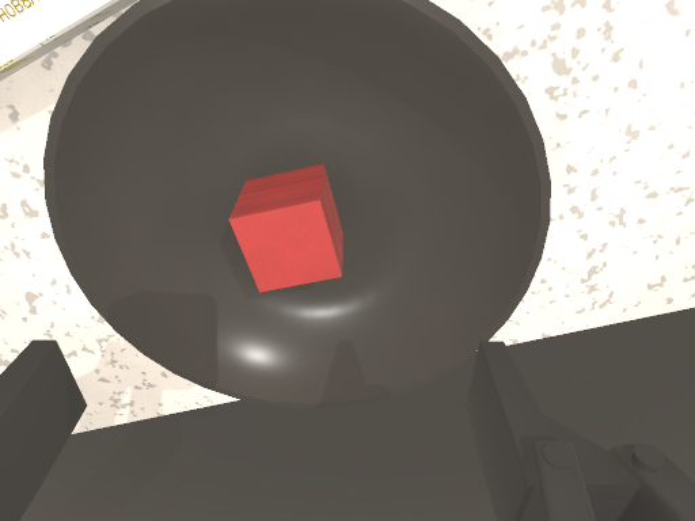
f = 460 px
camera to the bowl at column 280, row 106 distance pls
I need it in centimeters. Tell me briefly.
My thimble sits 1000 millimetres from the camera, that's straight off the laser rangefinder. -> I'd say 15.9 centimetres.
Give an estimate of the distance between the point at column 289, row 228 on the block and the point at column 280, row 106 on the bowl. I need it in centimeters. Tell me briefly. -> My estimate is 4.3 centimetres.
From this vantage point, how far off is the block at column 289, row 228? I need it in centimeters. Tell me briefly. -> 15.1 centimetres, roughly.
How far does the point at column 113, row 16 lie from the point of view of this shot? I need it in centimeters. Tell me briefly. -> That's 14.7 centimetres.
